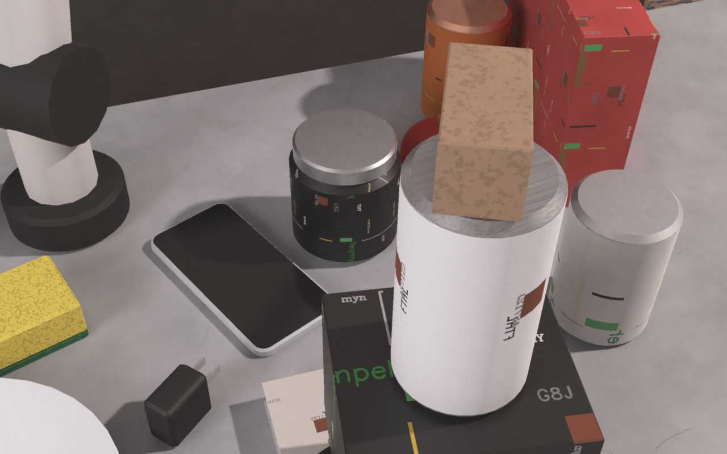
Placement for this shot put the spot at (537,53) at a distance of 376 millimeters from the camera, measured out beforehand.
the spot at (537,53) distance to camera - 376 millimeters.
